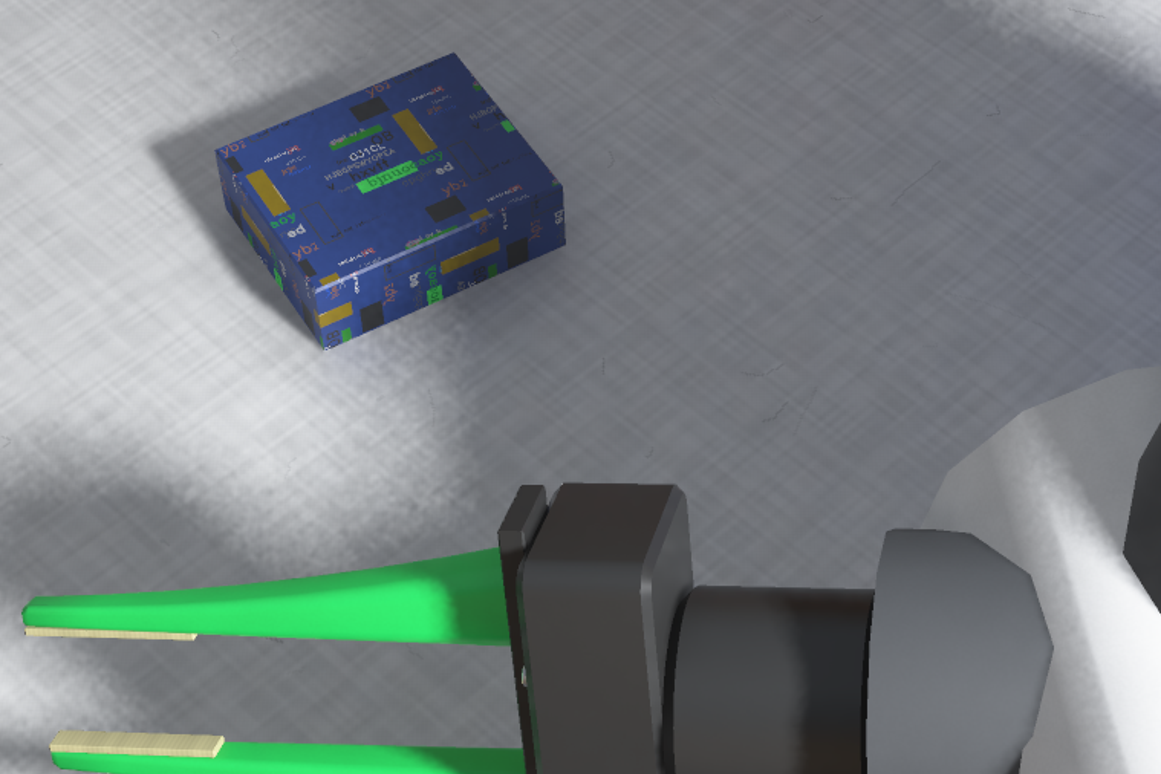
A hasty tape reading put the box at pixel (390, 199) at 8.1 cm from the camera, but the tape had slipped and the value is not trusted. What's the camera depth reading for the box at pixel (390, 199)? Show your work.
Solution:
True size ≈ 9.0 cm
Edges: (258, 255), (524, 138)
Apparent size = √((524 − 258)² + (255 − 138)²) = 291 px
Focal length ≈ 2630 px
Distance = focal length × true size / apparent size = 2630 × 9.0 / 291 = 81.3 cm
